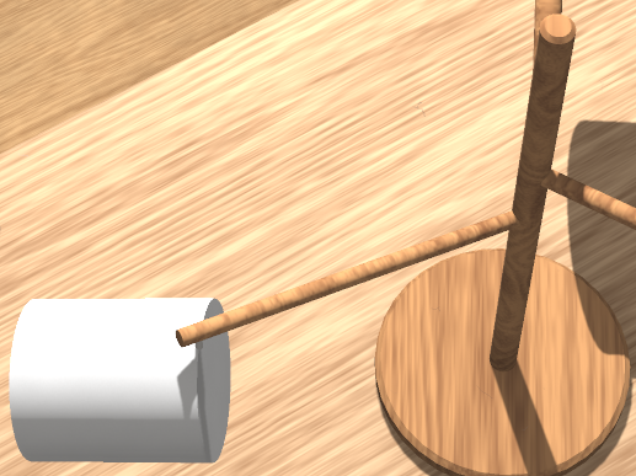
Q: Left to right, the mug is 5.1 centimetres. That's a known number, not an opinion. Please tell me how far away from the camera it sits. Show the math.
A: True span = 5.1 cm (as stated)
Opposite edges: (119, 299), (119, 461)
Span in the image = 461 - 299 = 162 px
Focal length ≈ 1970 px
Depth = focal length * true span / span in the image = 1970 * 5.1 / 162 = 62.0 cm
